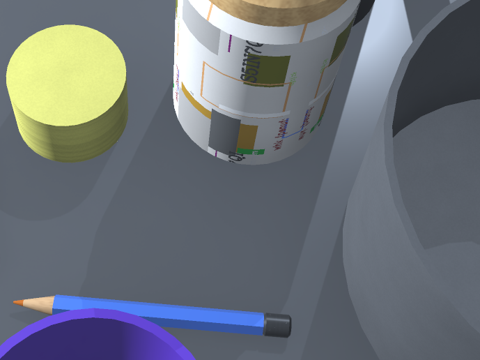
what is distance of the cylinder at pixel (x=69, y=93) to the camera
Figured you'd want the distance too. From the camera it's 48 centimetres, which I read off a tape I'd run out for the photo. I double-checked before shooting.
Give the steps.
Distance ≈ 48.0 cm (as stated)
No estimate is needed, so the answer is 48.0 cm.
